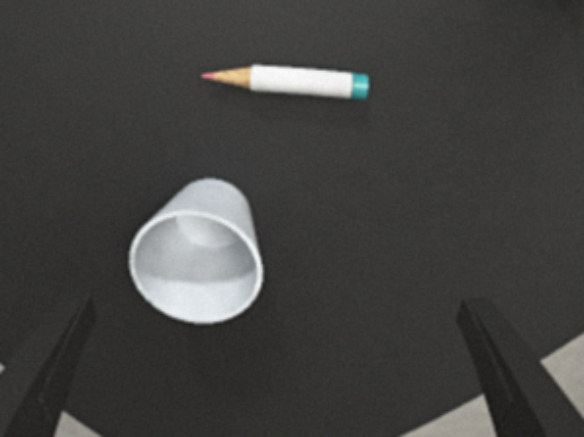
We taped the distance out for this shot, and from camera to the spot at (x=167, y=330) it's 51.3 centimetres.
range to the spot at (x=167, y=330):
51.3 centimetres
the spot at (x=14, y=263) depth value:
47 centimetres
